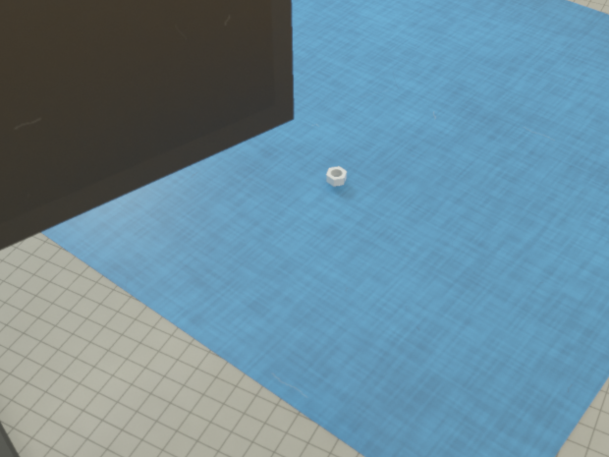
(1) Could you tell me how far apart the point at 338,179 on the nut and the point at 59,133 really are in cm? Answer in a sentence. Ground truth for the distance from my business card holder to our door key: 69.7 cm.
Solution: Measured in 3D, the distance from the point at 338,179 on the nut to the point at 59,133 is 20.6 cm.
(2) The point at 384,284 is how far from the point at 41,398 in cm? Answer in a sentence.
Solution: The 3D distance between the point at 41,398 and the point at 384,284 comes to 16.2 cm.
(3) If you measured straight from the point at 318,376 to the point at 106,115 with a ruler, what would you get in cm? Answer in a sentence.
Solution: The Euclidean distance from the point at 318,376 to the point at 106,115 measures 15.2 cm.
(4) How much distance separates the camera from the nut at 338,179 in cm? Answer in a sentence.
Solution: The camera is separated from the nut at 338,179 by 45.1 cm.
